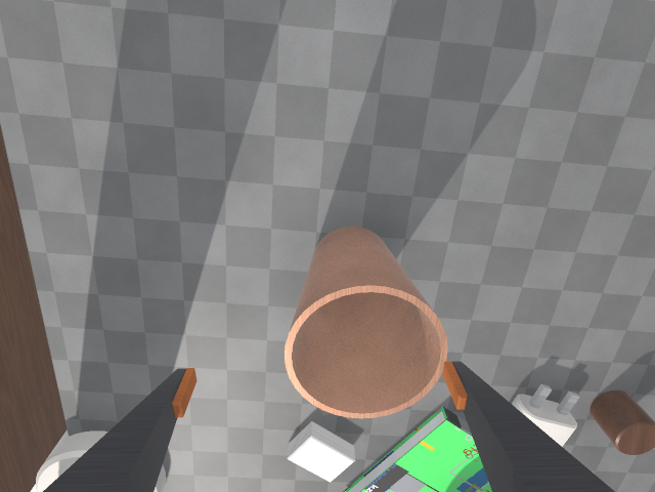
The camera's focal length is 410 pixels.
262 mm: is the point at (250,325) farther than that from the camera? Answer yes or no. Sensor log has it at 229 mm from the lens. No
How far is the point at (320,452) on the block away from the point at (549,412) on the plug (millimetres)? Straight line: 138 mm.
